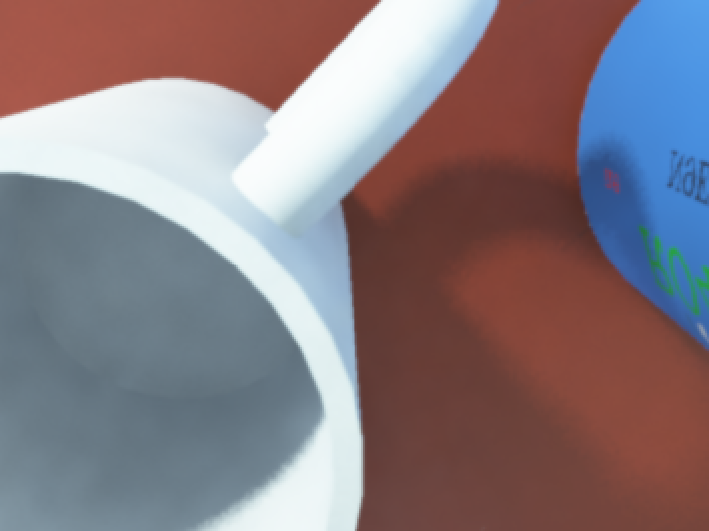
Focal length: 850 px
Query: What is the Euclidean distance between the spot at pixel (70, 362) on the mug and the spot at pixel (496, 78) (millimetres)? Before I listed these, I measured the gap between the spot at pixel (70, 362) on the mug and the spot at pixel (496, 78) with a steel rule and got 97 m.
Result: I think there's been a mix-up: it looks like 97 mm, not 97 m.
